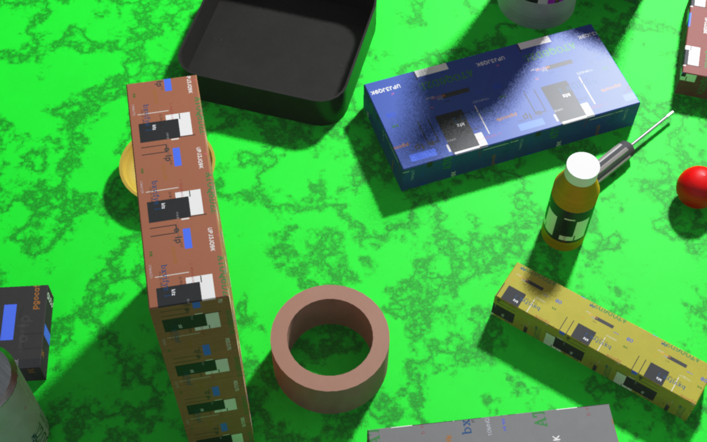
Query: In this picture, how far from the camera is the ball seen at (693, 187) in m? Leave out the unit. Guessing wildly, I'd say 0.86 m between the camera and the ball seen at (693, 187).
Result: 1.1
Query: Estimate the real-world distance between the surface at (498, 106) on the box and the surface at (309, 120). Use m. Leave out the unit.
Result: 0.2
